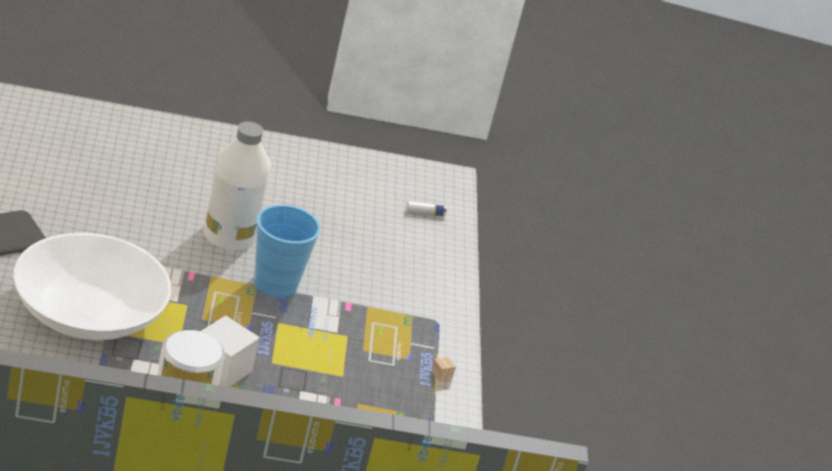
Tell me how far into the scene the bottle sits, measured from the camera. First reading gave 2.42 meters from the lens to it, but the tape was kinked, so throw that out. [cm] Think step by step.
Real size ≈ 6.3 cm
Opposite edges: (213, 180), (265, 190)
Size in the image = √((265 − 213)² + (190 − 180)²) = 53 px
Focal length ≈ 2150 px
Depth = focal length × real size / size in the image = 2150 × 6.3 / 53 = 255.6 cm
